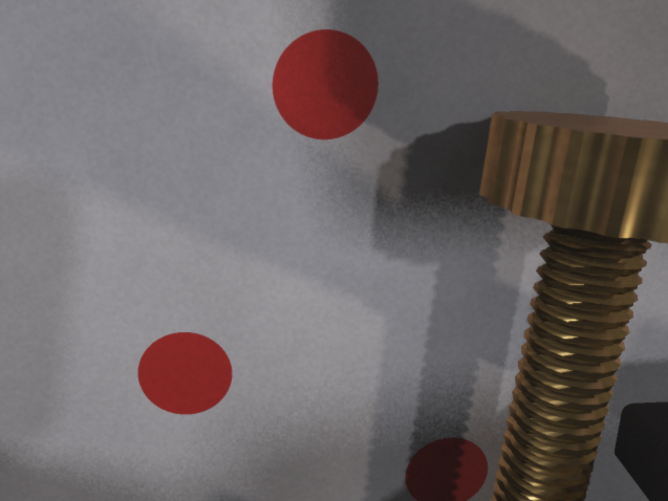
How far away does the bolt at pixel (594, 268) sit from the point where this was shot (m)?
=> 0.072 meters.
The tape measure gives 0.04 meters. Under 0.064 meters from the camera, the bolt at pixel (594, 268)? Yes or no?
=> Yes.
